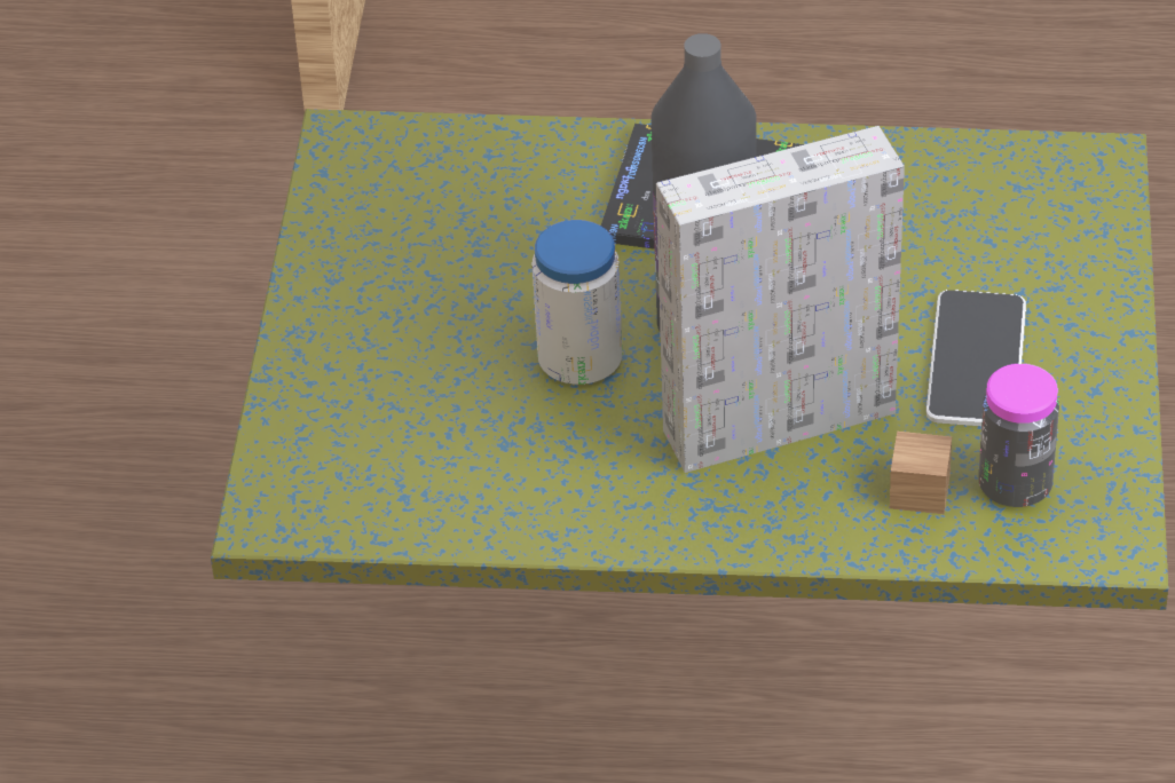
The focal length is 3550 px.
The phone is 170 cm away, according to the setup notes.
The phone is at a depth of 170 cm.
